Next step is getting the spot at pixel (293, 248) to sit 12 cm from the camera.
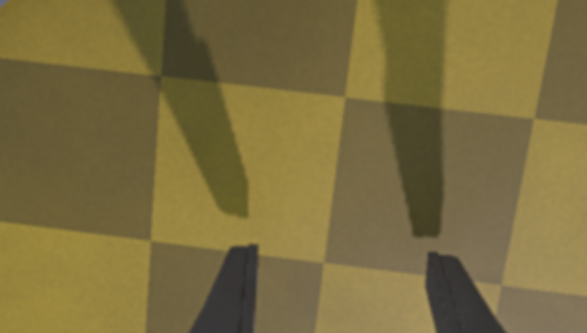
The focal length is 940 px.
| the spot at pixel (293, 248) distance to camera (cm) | 14.7 |
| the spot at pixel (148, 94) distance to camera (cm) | 13.9 |
